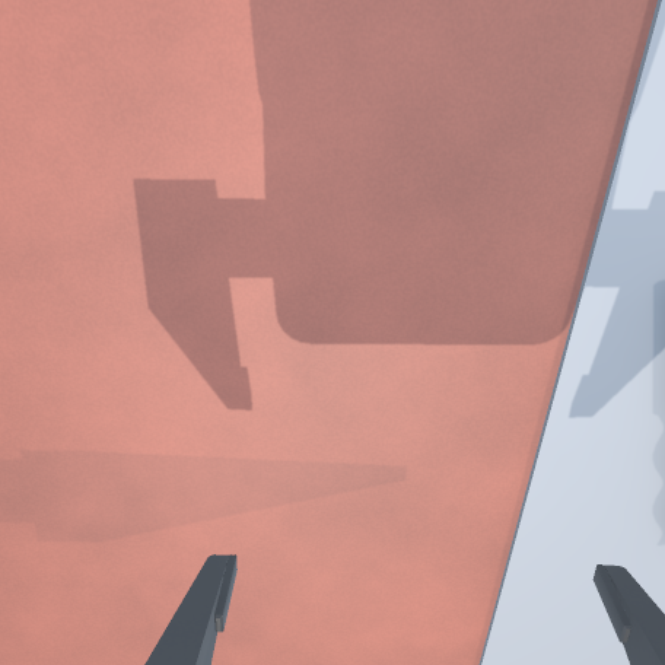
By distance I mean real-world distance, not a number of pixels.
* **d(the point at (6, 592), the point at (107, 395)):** 8.3 centimeters
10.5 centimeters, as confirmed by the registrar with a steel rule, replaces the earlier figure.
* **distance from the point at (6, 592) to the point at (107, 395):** 10.5 centimeters
